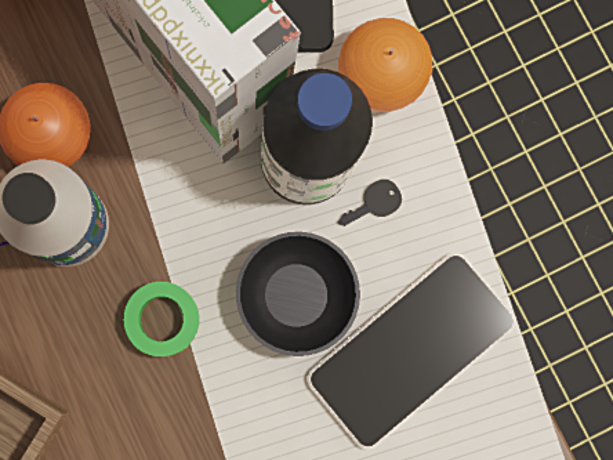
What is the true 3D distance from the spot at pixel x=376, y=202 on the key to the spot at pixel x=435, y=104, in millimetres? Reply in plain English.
Roughly 86 mm in a straight line.
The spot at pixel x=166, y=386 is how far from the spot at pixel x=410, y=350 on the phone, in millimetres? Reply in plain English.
About 176 mm, straight-line.
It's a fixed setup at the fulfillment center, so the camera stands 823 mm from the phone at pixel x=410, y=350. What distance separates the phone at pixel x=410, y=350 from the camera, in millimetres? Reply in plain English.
823 mm from the camera.
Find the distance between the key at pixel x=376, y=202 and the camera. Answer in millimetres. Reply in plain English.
The camera is 837 mm from the key at pixel x=376, y=202.
